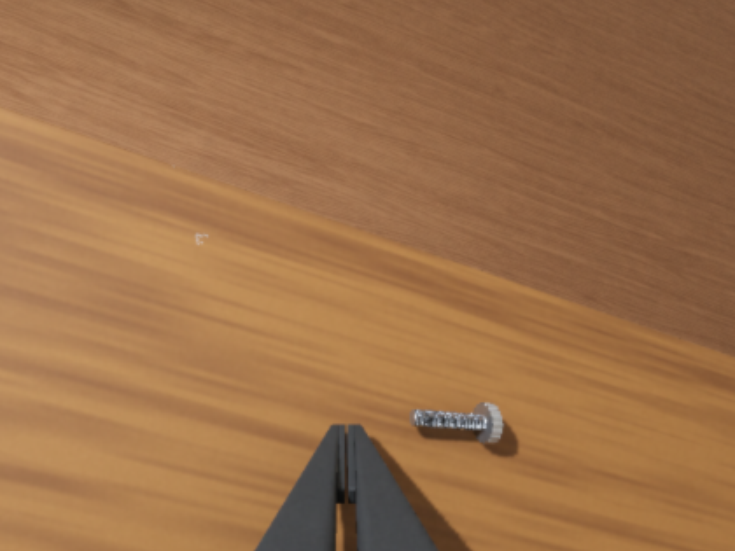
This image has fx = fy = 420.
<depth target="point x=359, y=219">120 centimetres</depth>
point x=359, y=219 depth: 120 centimetres.
